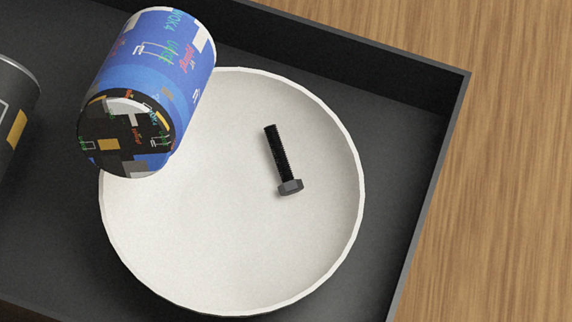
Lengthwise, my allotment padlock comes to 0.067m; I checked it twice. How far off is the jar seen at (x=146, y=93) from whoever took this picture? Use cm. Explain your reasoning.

Actual span ≈ 6.6 cm
Endpoints: (100, 69), (192, 115)
Span in pixels = √((192 − 100)² + (115 − 69)²) = 103 px
Focal length ≈ 1530 px
Distance = focal length × actual span / span in pixels = 1530 × 6.6 / 103 = 98.0 cm
